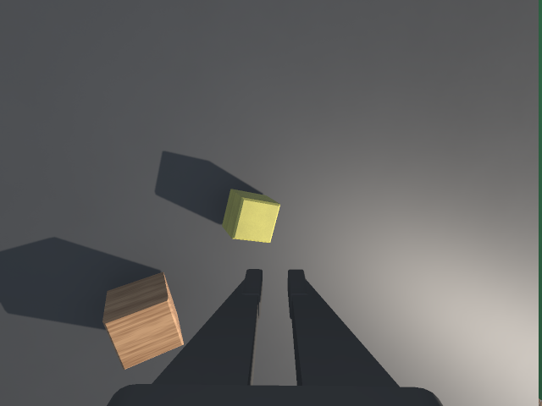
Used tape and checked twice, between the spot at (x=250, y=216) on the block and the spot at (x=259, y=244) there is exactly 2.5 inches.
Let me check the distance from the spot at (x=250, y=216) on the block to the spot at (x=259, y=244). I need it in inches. 2.5
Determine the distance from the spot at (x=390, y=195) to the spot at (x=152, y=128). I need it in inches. 10.9
